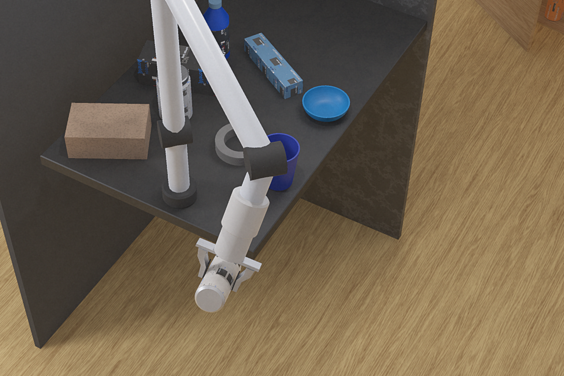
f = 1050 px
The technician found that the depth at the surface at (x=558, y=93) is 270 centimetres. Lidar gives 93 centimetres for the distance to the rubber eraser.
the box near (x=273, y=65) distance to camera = 178 centimetres
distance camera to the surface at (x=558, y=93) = 270 centimetres
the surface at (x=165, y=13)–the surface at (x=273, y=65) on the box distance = 45 centimetres
